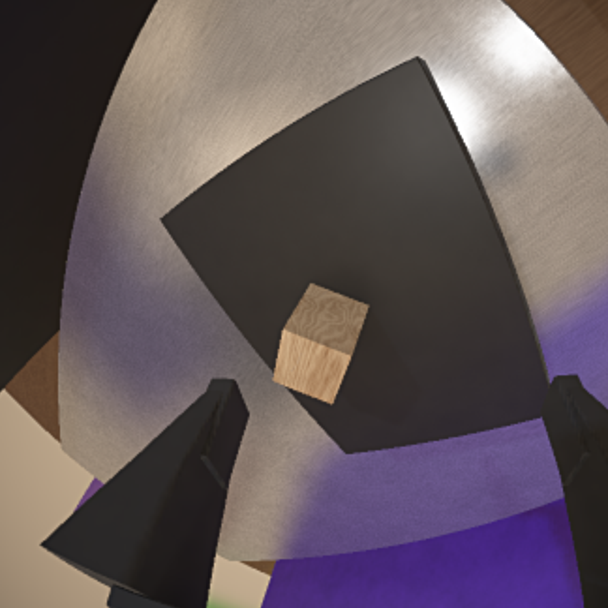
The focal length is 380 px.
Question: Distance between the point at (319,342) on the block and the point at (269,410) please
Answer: 23 cm

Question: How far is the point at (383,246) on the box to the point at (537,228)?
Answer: 10 cm

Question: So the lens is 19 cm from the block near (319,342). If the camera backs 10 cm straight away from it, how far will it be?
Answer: 29 cm

